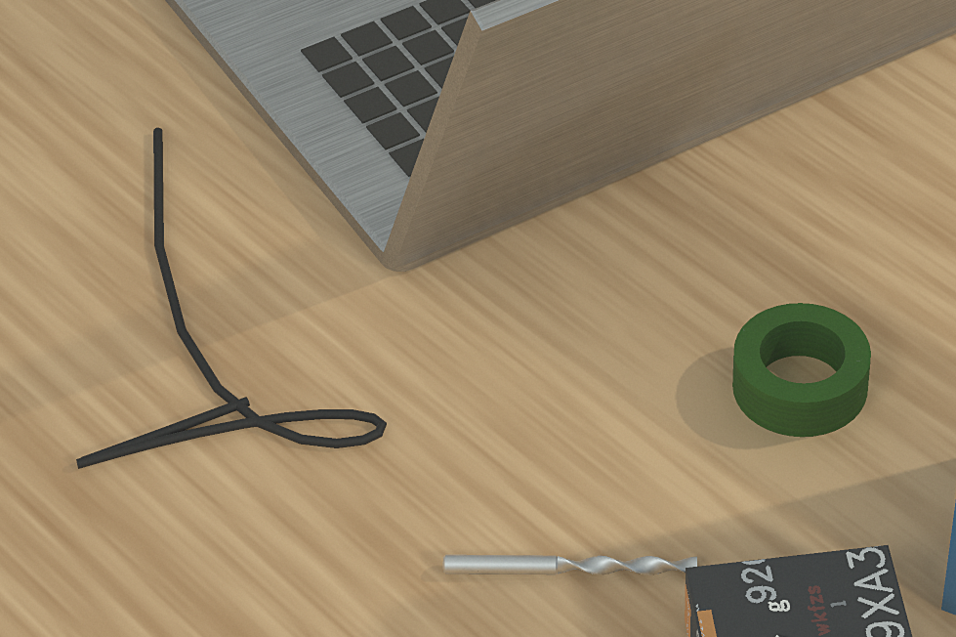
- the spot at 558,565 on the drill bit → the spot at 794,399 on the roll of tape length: 109 millimeters
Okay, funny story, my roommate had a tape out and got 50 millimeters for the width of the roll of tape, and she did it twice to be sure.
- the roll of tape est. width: 50 millimeters
